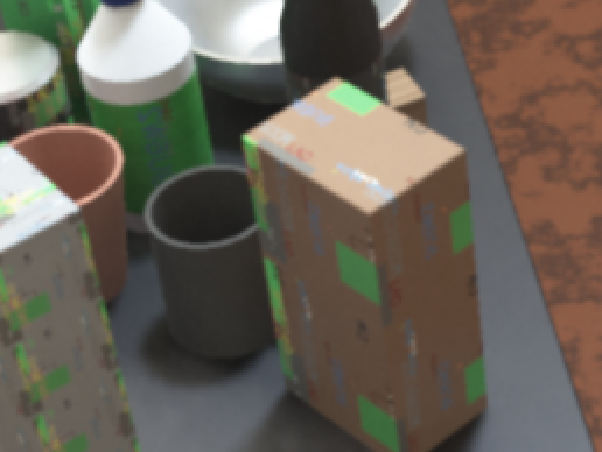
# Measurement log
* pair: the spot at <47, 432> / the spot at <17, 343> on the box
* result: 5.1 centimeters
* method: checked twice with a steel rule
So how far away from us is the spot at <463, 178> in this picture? It's 82.4 centimeters away.
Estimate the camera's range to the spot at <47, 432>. 84.3 centimeters.
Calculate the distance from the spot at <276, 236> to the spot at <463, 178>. I get 8.6 centimeters.
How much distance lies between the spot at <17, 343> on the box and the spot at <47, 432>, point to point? It comes to 5.1 centimeters.
